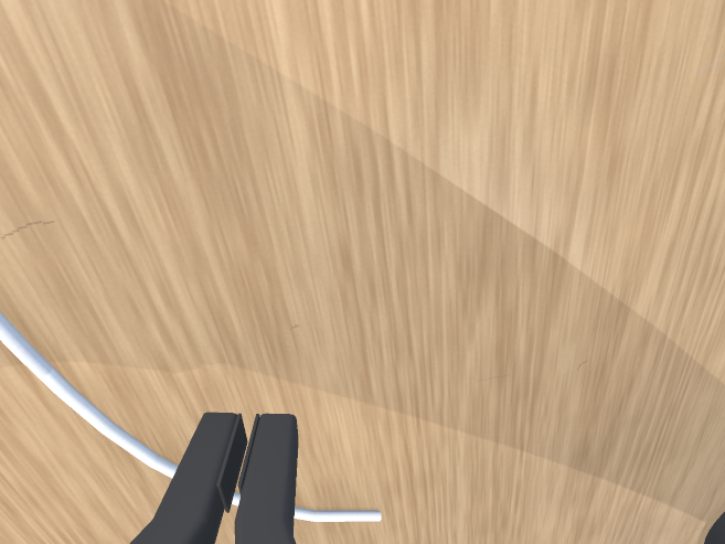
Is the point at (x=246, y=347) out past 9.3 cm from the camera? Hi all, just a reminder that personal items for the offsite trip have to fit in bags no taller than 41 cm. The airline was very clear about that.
yes
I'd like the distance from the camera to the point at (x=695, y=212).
12.6 cm
